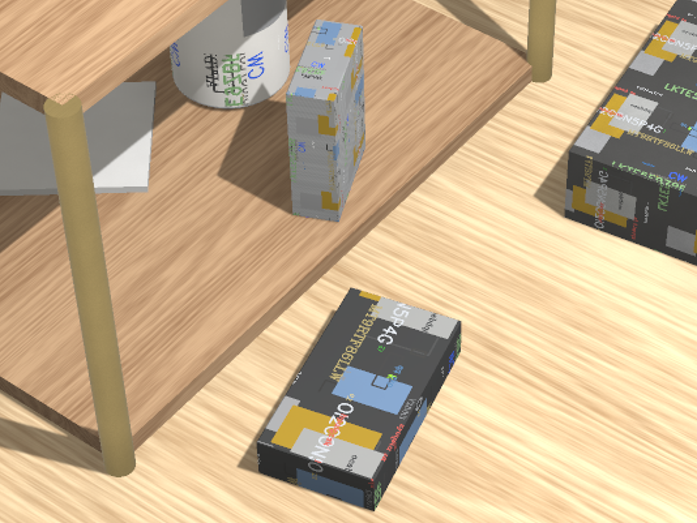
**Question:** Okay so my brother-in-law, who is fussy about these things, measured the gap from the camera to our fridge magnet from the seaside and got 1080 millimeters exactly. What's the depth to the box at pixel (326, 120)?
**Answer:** 1164 millimeters.

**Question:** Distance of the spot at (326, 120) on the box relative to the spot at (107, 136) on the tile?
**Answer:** 171 millimeters.

